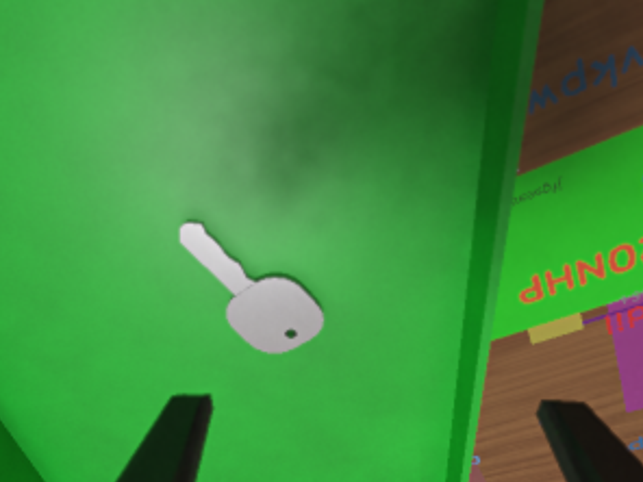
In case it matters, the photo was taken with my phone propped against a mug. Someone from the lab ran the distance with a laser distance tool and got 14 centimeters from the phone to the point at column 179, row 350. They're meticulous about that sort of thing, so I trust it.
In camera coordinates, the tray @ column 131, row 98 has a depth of 10 centimeters.
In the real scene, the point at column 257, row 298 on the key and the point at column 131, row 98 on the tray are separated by 6 centimeters, point to point.
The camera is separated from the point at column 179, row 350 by 14 centimeters.
